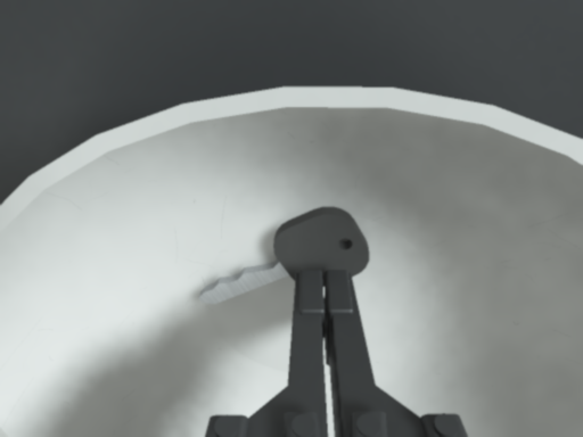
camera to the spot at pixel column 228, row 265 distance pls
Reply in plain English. It's about 14.1cm away.
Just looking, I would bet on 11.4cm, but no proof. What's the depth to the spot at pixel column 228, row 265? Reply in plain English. Its depth is about 14.1cm.
